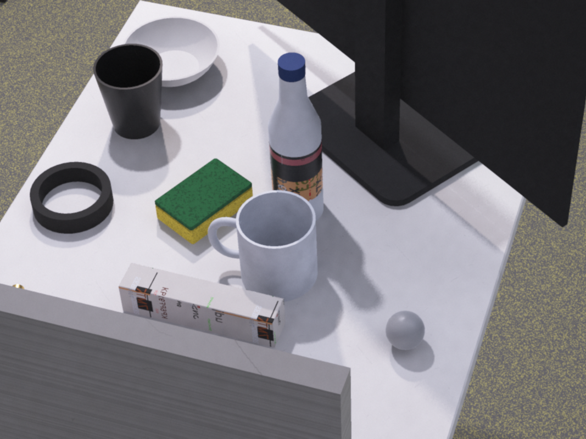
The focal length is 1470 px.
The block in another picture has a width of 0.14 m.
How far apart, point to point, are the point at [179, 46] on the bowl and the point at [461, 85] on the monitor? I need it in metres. 0.47
